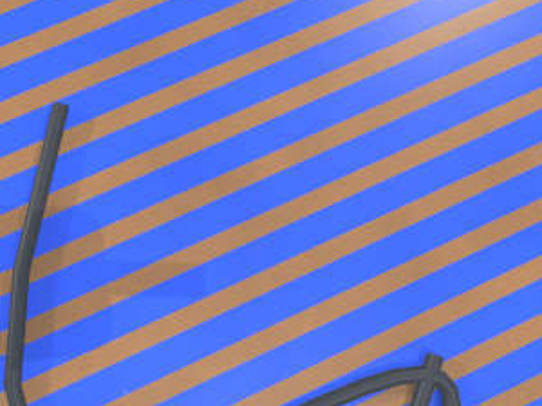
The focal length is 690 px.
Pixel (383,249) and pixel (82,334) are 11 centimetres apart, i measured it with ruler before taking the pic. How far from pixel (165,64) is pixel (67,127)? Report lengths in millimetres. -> 42 mm
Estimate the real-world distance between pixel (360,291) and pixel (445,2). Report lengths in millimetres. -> 113 mm
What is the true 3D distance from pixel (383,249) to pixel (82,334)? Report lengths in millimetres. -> 110 mm
